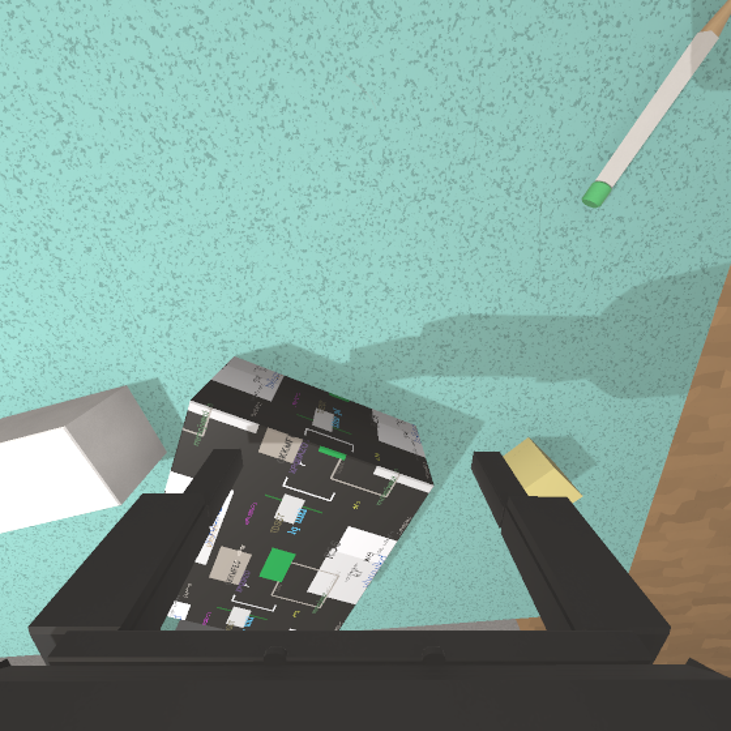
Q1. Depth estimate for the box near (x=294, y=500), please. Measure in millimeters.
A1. 179

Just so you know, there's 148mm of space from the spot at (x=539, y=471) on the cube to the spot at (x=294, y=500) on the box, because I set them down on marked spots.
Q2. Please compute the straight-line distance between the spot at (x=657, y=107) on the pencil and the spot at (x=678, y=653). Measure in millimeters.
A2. 2302

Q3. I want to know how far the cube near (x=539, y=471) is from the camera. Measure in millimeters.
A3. 203

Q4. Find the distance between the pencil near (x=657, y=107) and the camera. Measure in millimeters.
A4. 150

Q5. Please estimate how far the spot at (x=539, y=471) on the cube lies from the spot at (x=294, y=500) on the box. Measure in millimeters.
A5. 148

